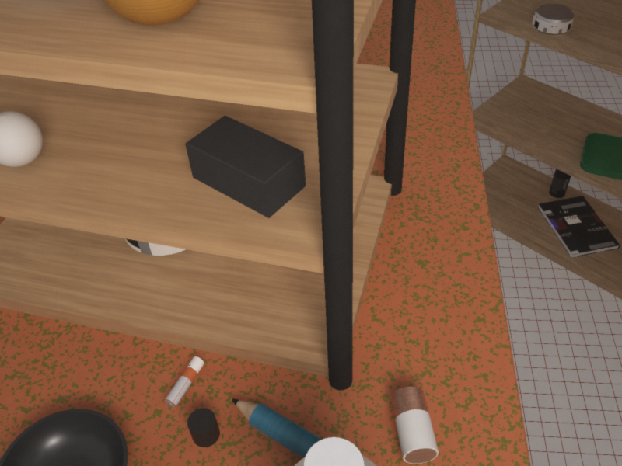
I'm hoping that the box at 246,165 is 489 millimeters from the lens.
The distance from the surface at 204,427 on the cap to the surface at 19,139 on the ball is 255 millimeters.
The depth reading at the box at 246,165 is 444 millimeters.
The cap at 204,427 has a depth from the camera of 484 millimeters.
